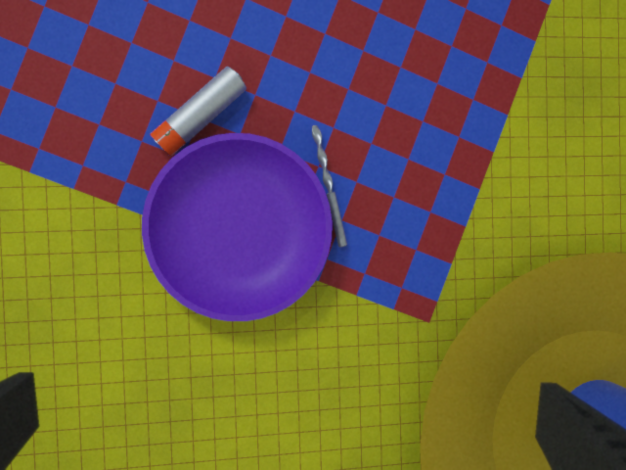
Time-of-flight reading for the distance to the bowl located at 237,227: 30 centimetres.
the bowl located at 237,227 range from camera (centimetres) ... 30
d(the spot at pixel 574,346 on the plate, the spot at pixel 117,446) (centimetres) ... 25
